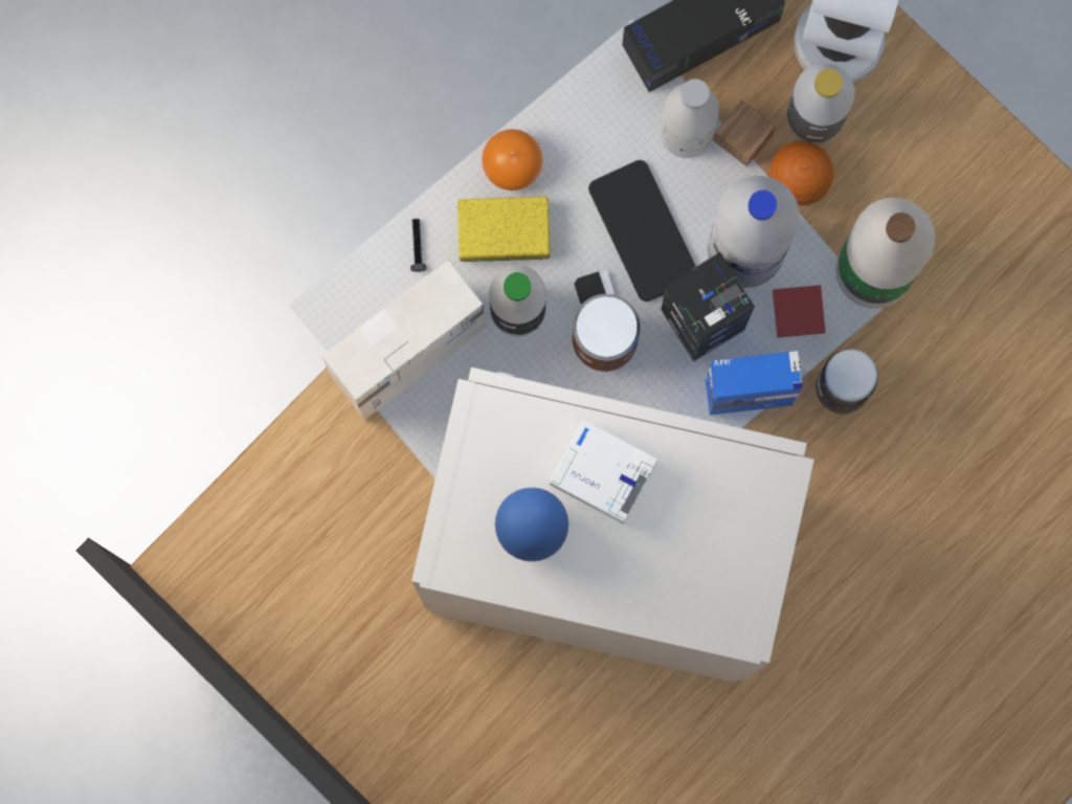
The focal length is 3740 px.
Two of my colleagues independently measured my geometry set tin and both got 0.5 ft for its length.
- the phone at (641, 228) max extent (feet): 0.5
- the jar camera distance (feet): 13.4
